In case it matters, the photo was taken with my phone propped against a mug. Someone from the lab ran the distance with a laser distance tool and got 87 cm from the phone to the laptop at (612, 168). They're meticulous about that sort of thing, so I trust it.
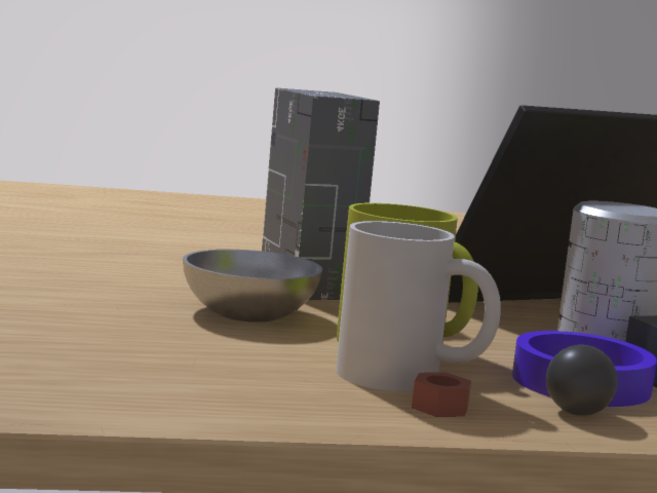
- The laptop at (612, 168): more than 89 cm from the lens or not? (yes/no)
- No
